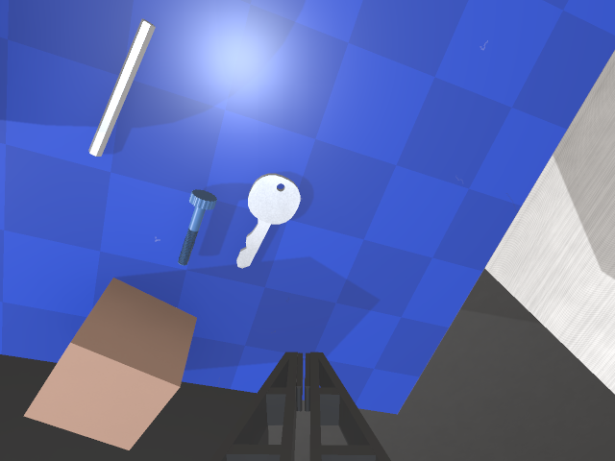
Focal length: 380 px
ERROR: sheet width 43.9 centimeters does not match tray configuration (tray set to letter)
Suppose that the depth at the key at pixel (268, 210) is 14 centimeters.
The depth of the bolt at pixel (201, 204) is 13 centimeters.
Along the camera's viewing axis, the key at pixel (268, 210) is 14 centimeters out.
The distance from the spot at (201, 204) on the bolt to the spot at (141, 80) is 4.3 centimeters.
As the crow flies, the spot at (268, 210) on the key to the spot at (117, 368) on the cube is 7.2 centimeters.
